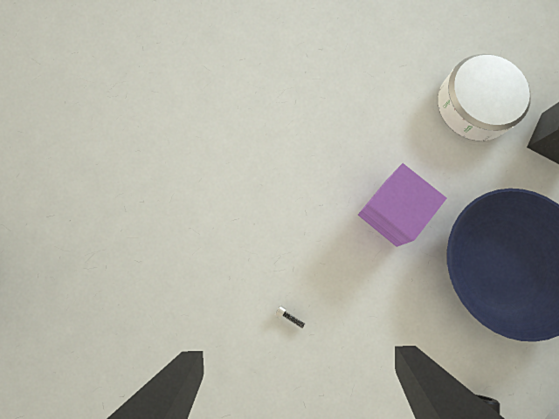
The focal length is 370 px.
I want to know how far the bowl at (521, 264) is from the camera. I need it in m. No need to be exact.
around 0.35 metres

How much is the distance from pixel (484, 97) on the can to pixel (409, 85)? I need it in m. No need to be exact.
around 0.08 metres

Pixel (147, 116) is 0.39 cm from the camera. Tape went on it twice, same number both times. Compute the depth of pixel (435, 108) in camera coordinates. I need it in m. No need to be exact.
around 0.39 metres

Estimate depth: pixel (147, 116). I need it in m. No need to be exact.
It looks closer to 0.39 metres, so I'd double-check that 0.39 cm.

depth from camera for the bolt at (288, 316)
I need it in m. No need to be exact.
around 0.34 metres

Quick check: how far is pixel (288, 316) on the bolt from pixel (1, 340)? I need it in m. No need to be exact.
around 0.26 metres

